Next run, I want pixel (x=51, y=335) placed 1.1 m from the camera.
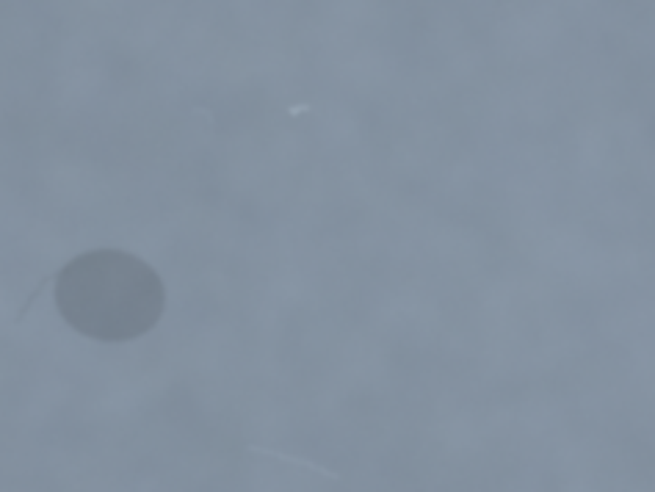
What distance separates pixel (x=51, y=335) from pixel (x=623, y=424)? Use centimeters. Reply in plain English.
approx 5.6 cm

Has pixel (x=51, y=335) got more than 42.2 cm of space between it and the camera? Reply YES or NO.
NO.

